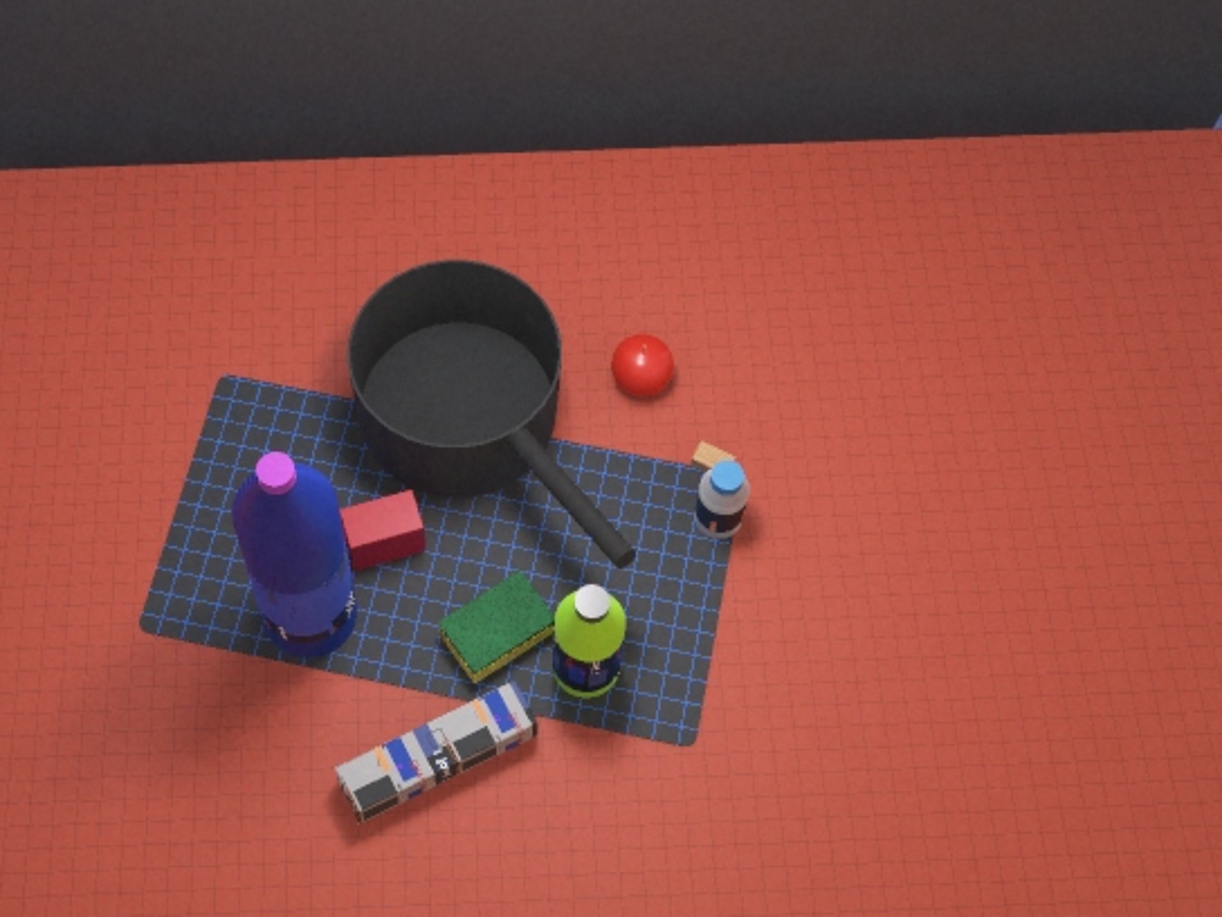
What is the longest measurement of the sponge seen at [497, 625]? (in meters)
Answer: ~0.09 metres.
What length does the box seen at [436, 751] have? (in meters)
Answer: ~0.18 metres.
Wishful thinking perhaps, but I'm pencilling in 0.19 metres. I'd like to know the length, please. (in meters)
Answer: ~0.18 metres.
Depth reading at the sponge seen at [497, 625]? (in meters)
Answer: ~1.79 metres.
